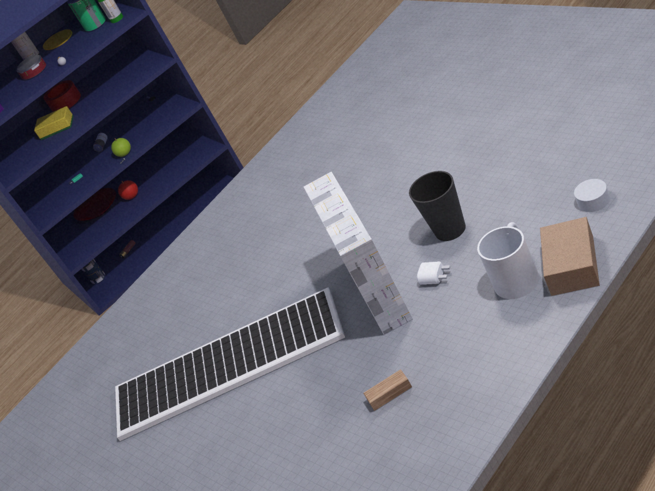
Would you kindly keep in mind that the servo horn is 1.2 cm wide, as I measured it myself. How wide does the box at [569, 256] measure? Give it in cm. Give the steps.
Depth ≈ 163.6 cm
Edge pixels: (542, 261), (594, 250)
Apparent span = √((594 − 542)² + (261 − 250)²) = 53 px
Focal length ≈ 1040 px
True span = depth × apparent span ÷ focal length = 163.6 × 53 ÷ 1040 = 8.3 cm
